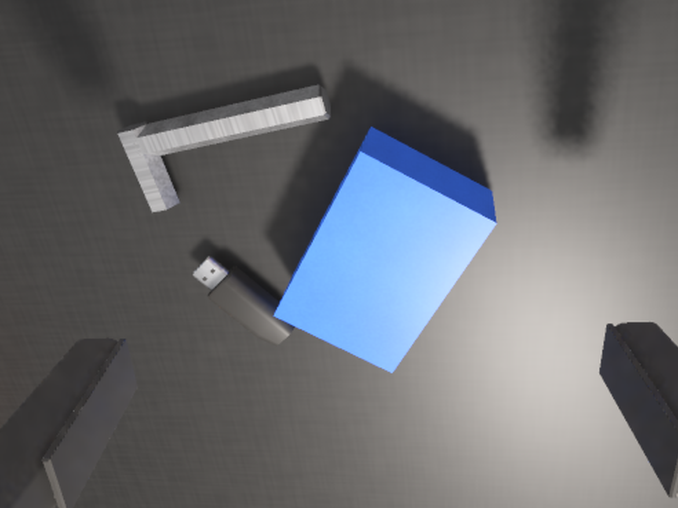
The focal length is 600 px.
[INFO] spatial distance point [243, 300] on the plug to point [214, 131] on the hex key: 47 mm
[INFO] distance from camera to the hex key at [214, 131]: 143 mm
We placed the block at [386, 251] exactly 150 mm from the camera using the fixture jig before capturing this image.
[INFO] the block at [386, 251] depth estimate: 150 mm
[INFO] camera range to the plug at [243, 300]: 179 mm
